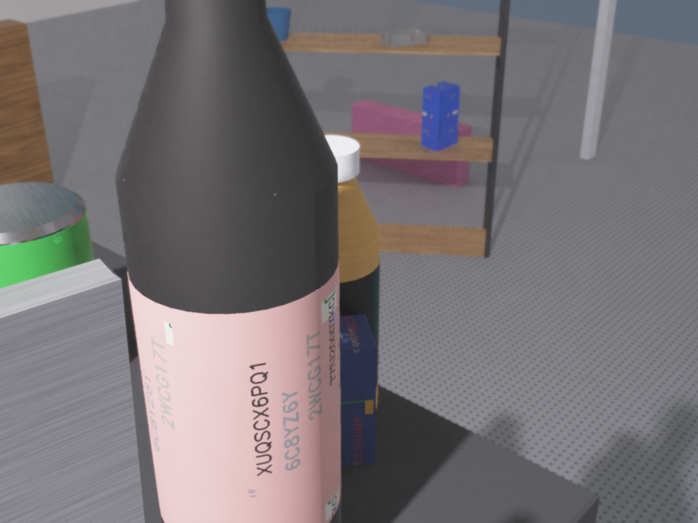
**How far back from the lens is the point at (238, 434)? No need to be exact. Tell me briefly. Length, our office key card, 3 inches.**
Estimated at 12 inches.

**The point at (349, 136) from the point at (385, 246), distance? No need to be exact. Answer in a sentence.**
It comes to 13 inches.

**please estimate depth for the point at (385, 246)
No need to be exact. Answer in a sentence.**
The camera is 101 inches from the point at (385, 246).

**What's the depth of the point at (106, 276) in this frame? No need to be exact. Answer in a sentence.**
The point at (106, 276) sits about 6 inches away.

